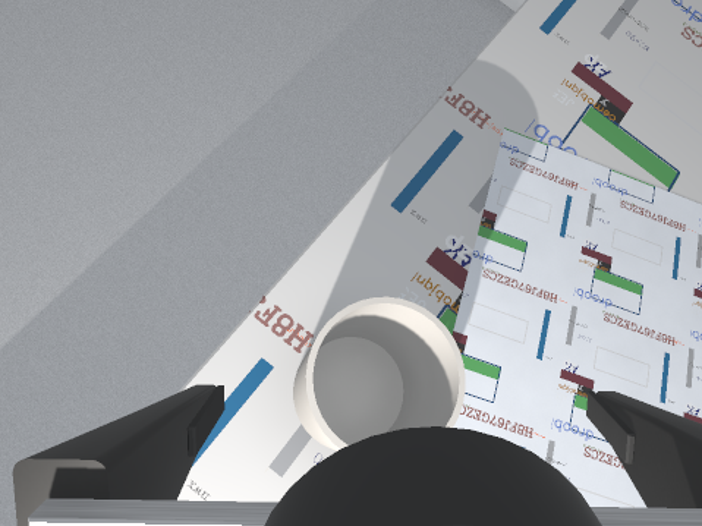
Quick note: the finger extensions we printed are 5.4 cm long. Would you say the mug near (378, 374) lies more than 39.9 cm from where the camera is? No.
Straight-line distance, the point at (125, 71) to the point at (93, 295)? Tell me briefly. roughly 50.9 cm
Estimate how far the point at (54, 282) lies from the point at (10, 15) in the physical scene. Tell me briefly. That's roughly 62.5 cm.
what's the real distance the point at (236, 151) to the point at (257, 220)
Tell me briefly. That's roughly 16.8 cm.
